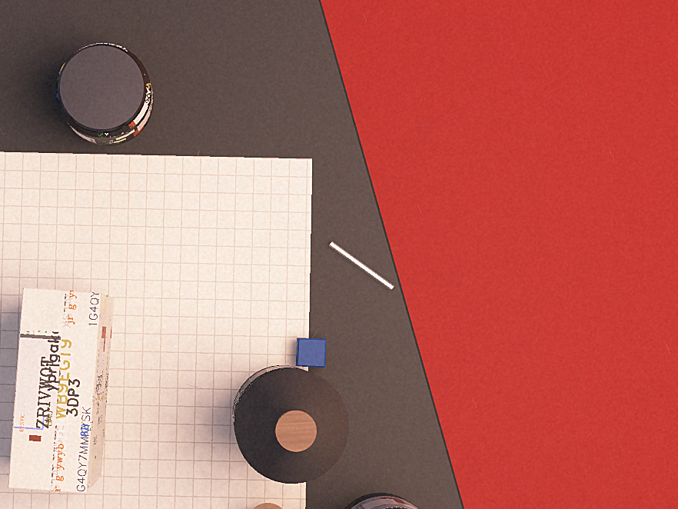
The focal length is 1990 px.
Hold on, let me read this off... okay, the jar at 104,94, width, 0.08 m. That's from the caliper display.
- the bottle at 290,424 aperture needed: 0.09 m.
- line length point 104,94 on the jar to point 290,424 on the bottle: 0.37 m.
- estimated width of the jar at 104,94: 0.08 m.
